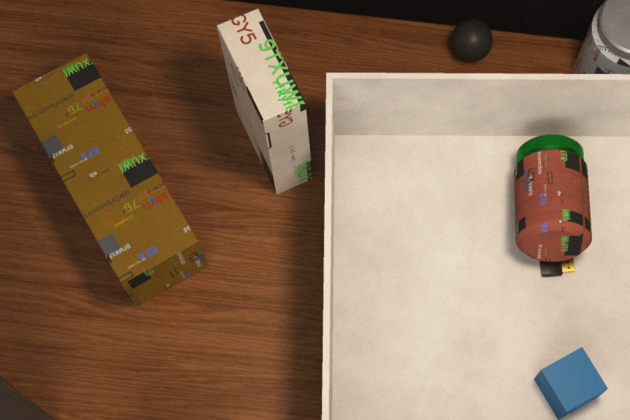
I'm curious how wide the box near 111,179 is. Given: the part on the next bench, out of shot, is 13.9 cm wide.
7.3 cm
